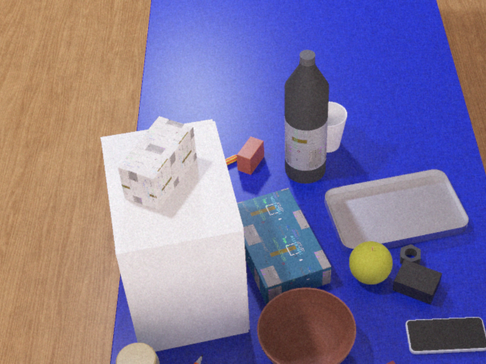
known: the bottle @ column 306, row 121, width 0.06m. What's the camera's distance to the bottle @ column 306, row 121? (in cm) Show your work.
Physical size = 6.0 cm (as stated)
Edge pixels: (285, 116), (327, 116)
Size in pixels = 327 − 285 = 42 px
Focal length ≈ 840 px
Depth = focal length × physical size ÷ size in pixels = 840 × 6.0 ÷ 42 = 120.0 cm
